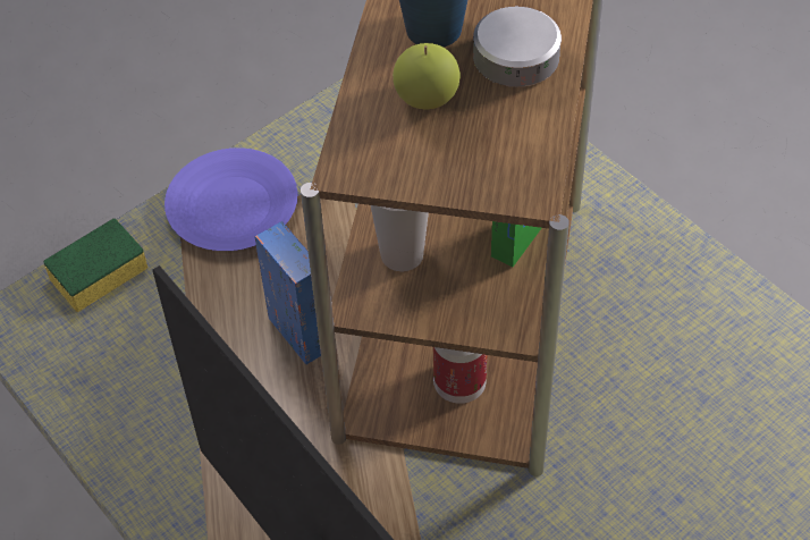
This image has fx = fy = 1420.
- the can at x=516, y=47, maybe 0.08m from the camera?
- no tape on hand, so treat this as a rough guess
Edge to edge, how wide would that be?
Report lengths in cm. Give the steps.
Distance ≈ 136.6 cm
Edge pixels: (473, 47), (559, 47)
Size in the image = 559 - 473 = 86 px
Real size = distance · size in the image / focal length = 136.6 · 86 / 1420 = 8.3 cm
